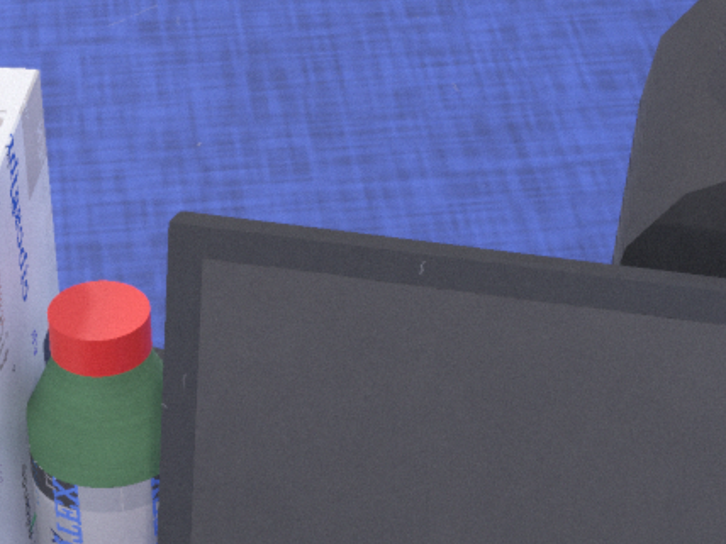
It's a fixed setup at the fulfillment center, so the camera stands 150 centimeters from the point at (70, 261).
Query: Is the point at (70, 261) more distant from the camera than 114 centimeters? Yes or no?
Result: Yes
